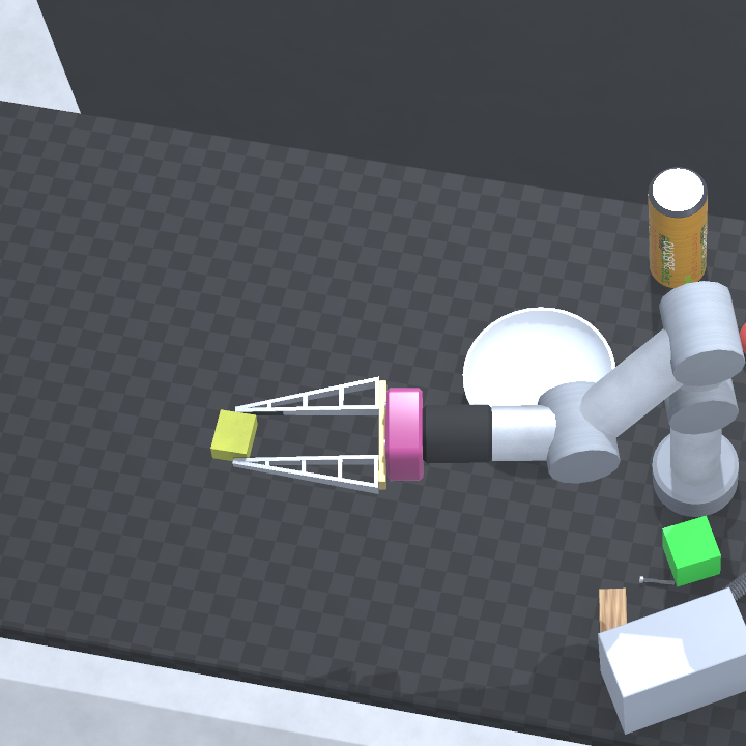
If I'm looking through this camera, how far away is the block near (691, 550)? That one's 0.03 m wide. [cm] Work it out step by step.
True size ≈ 3.0 cm (given)
Opposite edges: (667, 558), (716, 543)
Size in the image = sqrt((716 - 667)^2 + (558 - 543)^2) = 51 px
Focal length ≈ 2360 px
Depth = focal length * true size / size in the image = 2360 * 3.0 / 51 = 138.8 cm
